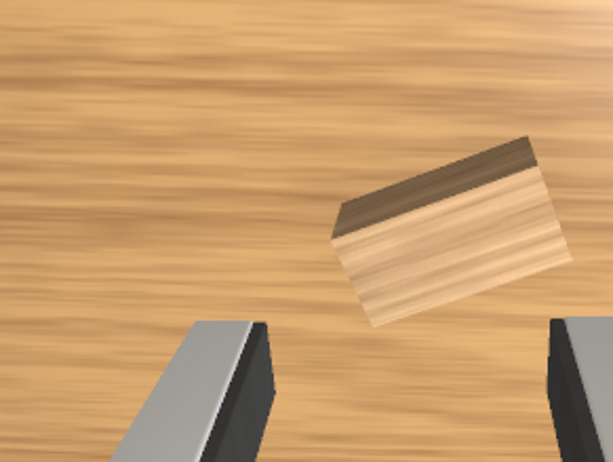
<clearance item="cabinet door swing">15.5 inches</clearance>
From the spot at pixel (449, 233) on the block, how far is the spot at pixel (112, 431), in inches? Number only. 7.7
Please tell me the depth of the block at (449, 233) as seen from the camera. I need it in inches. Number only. 10
